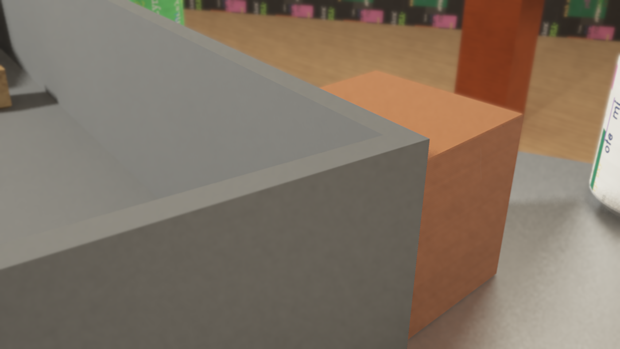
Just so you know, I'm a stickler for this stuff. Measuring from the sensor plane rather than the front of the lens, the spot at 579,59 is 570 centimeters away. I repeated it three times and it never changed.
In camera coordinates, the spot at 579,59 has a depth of 570 centimeters.
